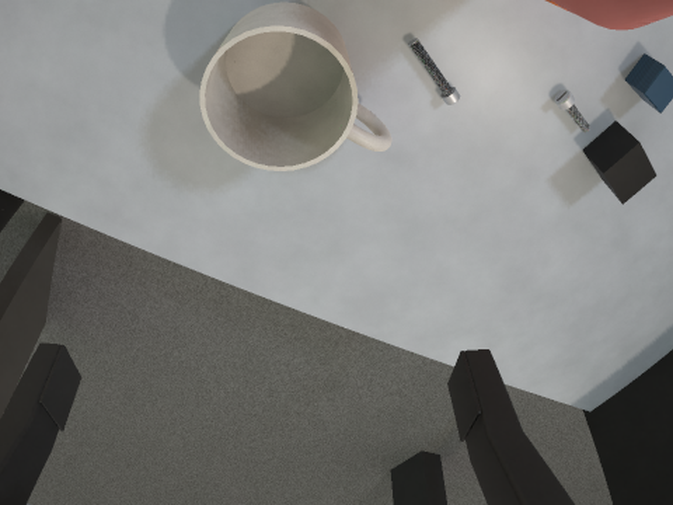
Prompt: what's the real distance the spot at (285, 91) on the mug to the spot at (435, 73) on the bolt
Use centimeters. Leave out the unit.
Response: 10.6

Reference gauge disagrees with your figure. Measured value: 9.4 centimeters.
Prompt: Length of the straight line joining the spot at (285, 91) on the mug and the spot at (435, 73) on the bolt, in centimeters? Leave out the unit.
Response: 9.4

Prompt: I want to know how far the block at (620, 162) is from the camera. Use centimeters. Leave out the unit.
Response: 28.1

